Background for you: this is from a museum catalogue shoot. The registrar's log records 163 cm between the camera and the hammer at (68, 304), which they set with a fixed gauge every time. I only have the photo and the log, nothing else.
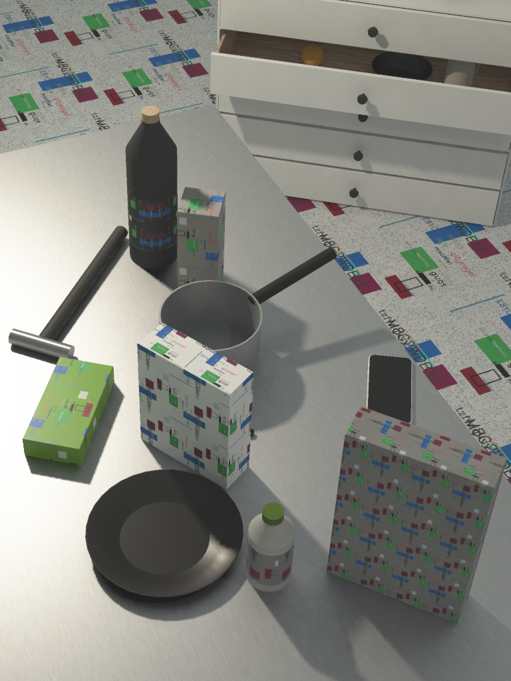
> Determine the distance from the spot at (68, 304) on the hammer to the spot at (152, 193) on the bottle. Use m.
0.18
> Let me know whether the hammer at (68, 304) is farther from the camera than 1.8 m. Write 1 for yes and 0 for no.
0
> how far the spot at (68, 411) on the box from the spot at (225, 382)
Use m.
0.24
